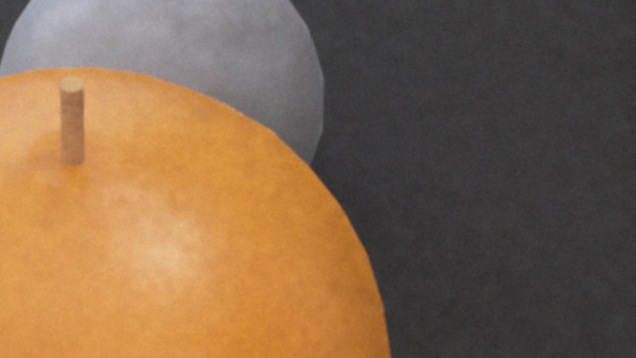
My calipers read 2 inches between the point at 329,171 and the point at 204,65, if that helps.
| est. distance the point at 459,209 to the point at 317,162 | 1 inch |
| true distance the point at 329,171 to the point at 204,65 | 2 inches |
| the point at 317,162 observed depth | 25 inches |
